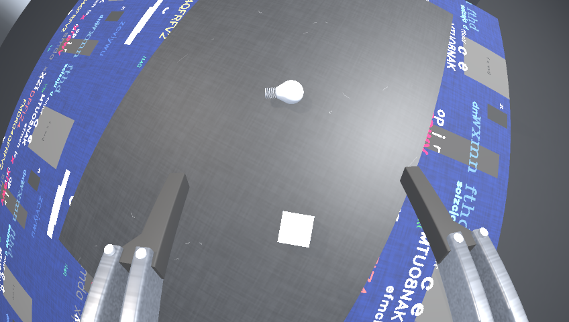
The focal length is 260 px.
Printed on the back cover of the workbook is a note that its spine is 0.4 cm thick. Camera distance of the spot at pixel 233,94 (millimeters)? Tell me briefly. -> The z-distance from the camera to the spot at pixel 233,94 is 319 mm.
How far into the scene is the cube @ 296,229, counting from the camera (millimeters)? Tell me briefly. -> The cube @ 296,229 sits 247 mm from the camera.
